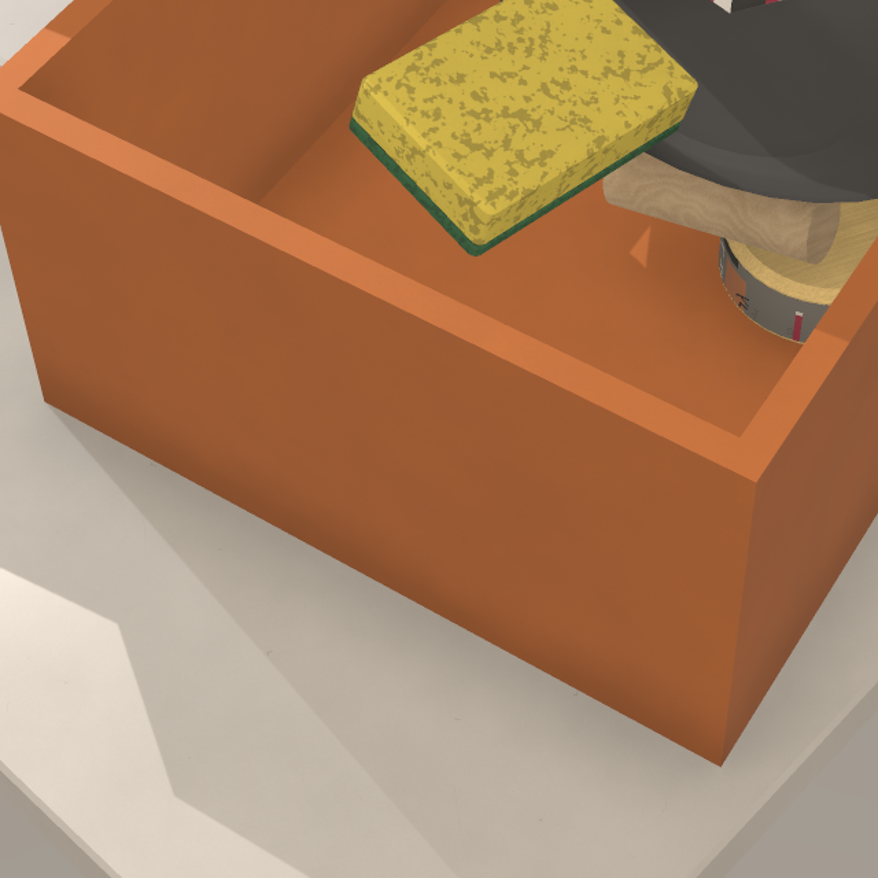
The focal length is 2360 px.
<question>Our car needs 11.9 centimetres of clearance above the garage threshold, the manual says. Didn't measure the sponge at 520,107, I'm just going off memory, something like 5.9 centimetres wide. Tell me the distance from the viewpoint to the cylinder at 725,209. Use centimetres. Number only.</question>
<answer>90.8</answer>
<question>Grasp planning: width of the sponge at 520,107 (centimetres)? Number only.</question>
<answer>7.4</answer>
